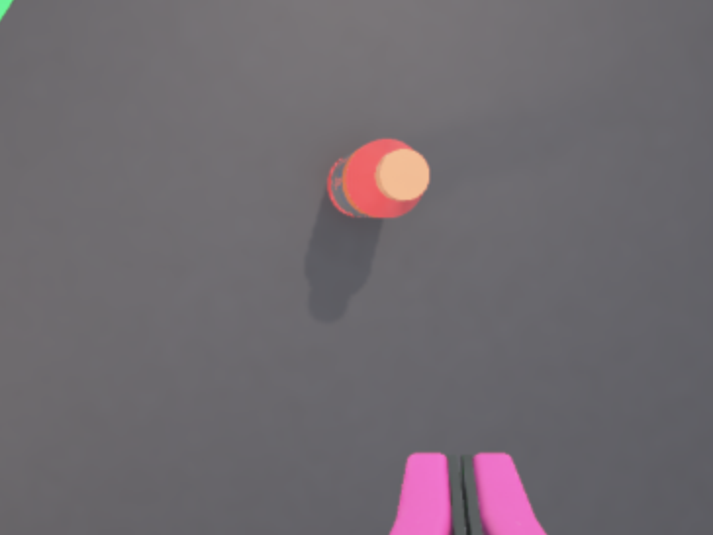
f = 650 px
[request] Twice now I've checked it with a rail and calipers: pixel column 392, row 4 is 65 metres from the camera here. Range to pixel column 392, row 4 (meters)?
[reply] I think there's been a mix-up: it looks like 0.511 metres, not 65 metres.
